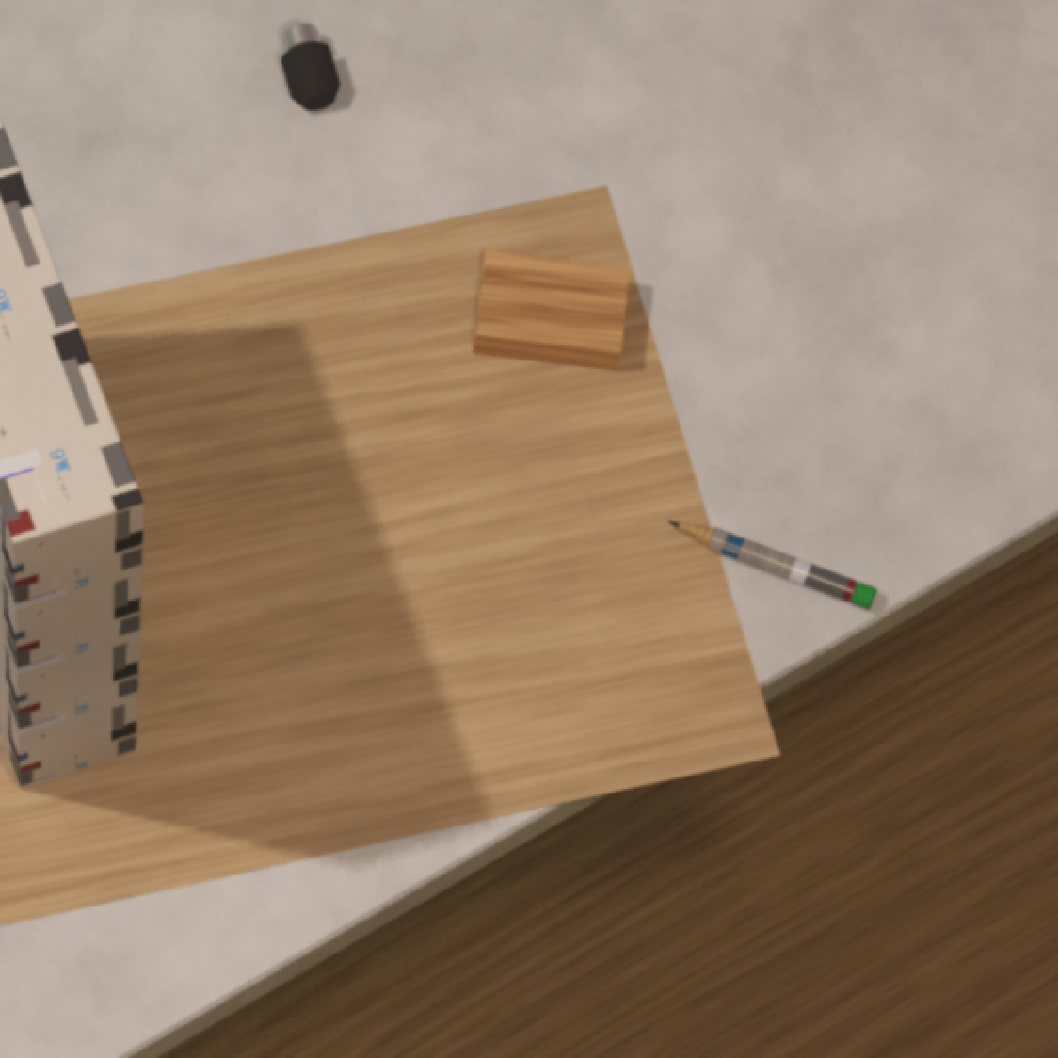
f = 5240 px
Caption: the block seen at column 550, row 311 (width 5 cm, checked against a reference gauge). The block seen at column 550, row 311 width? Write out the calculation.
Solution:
True span ≈ 5.0 cm (given)
No estimate is needed, so the answer is 5.0 cm.
